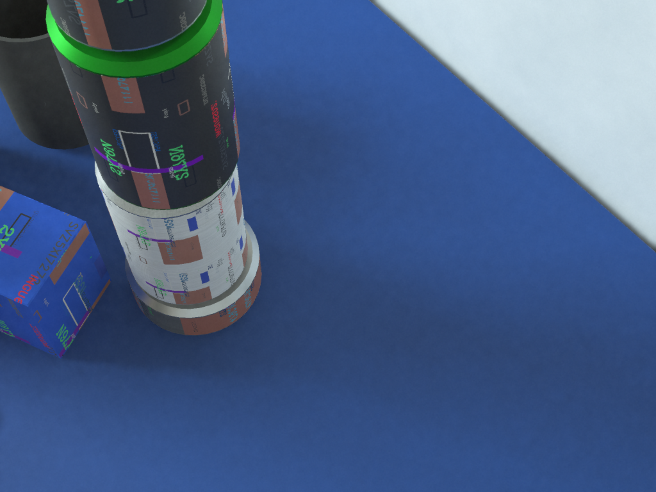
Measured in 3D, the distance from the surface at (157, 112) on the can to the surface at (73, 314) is 22.1 cm.
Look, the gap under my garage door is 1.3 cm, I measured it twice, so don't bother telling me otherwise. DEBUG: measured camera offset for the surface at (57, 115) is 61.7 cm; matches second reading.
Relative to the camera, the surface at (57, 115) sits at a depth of 61.7 cm.
